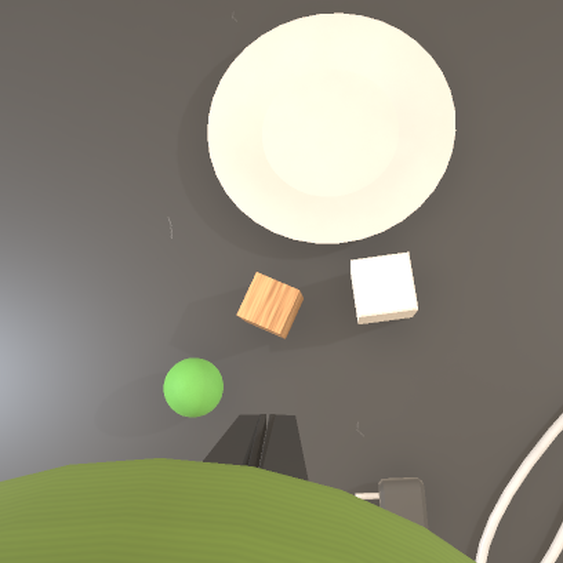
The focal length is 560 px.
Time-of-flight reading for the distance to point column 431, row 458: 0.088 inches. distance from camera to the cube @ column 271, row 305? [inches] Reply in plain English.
It's roughly 15.7 inches from the lens.
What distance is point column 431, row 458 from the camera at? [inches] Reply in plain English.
That 0.088 inches doesn't fit this picture. I'd estimate 15.6 inches.
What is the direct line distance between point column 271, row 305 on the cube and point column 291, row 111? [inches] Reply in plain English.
It's about 6.7 inches.
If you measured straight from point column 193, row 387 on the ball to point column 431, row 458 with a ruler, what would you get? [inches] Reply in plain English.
Roughly 7 inches in a straight line.
